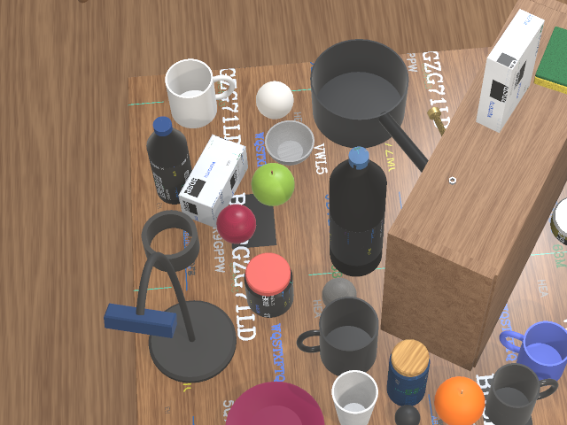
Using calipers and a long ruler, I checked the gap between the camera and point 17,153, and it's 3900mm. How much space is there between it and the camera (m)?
3.9 meters from the camera.
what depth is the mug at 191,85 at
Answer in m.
3.01 meters.
